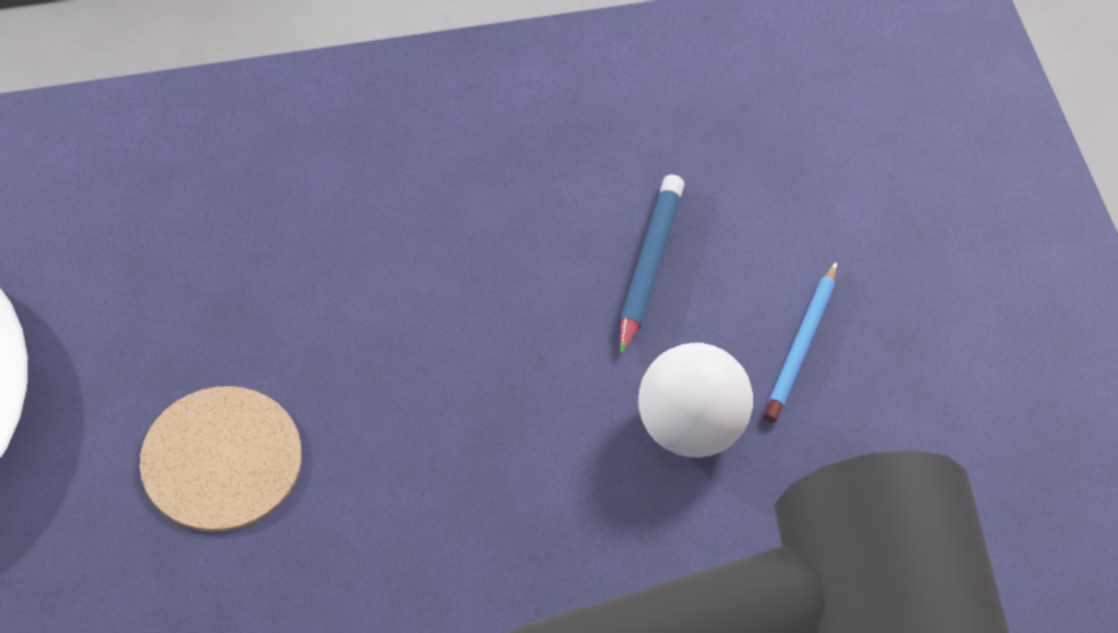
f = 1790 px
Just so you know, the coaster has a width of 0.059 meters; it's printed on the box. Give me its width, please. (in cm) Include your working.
Physical span = 5.9 cm (your figure)
Answer: 5.9 cm
